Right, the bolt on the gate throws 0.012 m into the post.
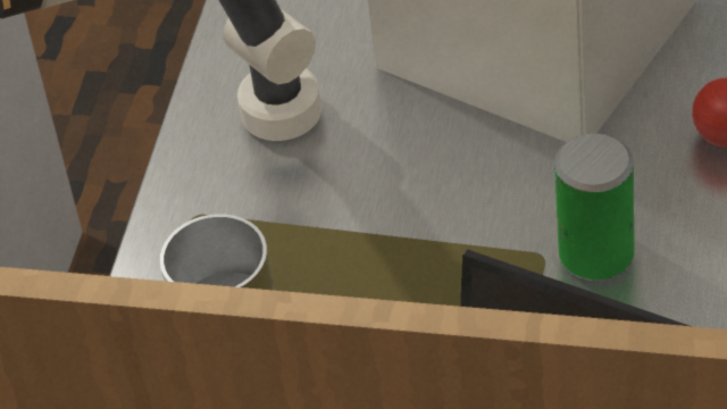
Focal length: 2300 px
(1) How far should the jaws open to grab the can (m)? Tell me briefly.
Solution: Just about 0.06 m.
